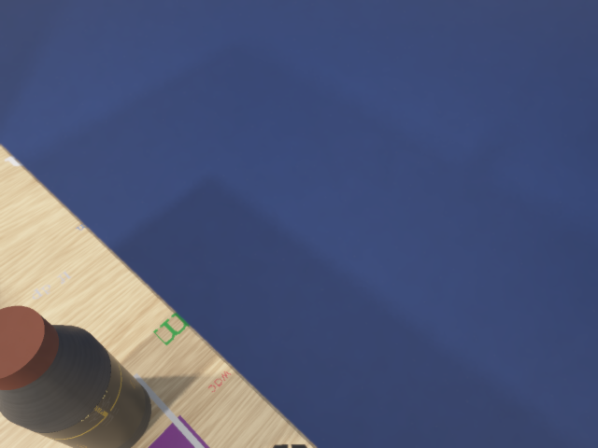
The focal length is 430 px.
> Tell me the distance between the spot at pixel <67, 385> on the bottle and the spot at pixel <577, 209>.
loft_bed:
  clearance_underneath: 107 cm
Looks like 172 cm.
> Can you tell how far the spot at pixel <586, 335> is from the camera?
Around 123 cm.
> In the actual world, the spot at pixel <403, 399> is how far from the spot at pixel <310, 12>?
roughly 197 cm
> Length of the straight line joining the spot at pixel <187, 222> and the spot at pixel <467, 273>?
About 93 cm apart.
